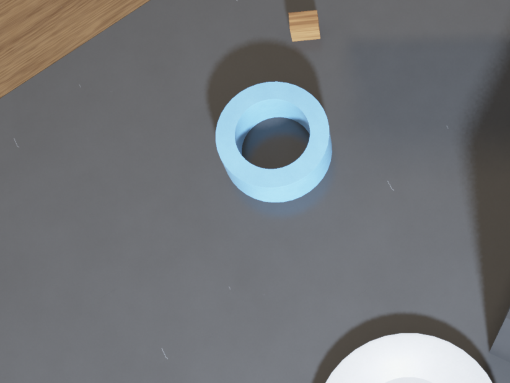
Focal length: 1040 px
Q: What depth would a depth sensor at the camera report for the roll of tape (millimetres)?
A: Approx. 1079mm
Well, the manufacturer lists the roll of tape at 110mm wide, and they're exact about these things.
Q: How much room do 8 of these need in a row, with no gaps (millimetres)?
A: 880mm
